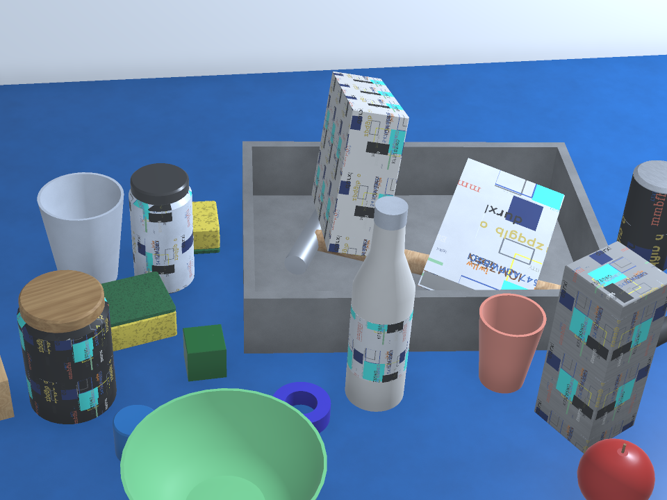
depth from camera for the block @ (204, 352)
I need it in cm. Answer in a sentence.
The z-distance from the camera to the block @ (204, 352) is 115.9 cm.
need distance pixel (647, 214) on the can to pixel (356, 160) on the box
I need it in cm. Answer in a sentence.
Going straight from pixel (647, 214) on the can to pixel (356, 160) on the box covers 35.4 cm.
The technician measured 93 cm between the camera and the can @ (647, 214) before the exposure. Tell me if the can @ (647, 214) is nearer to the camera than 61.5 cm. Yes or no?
no
